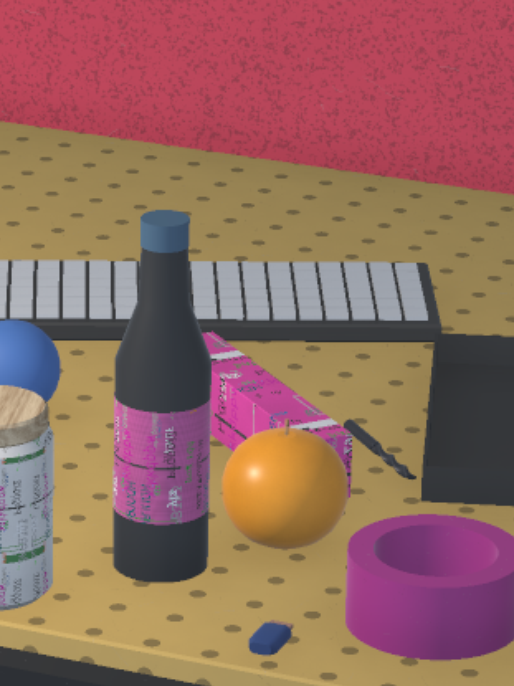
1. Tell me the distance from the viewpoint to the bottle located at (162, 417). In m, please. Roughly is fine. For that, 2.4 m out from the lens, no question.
2.4 m
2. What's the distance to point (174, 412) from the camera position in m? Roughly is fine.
2.4 m
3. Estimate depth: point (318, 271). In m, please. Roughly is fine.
2.9 m
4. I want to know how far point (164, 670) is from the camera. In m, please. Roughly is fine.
2.4 m
